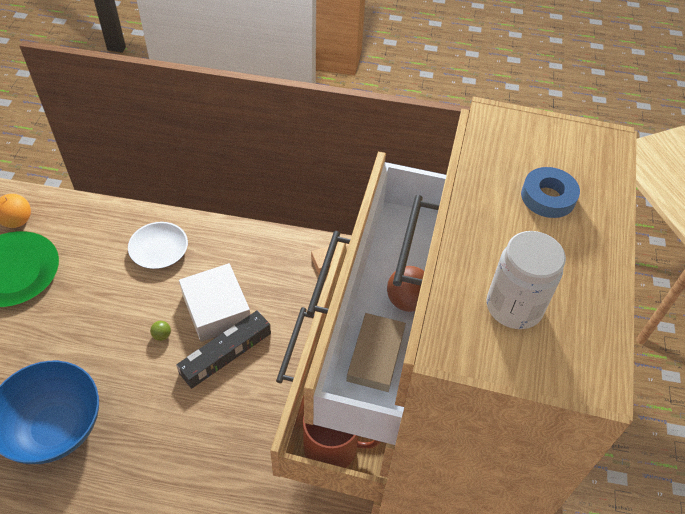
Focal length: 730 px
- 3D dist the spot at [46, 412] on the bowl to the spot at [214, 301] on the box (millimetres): 366
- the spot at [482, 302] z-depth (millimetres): 821
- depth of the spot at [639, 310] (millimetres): 2321
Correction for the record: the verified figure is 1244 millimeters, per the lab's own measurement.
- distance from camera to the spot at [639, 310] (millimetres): 1244
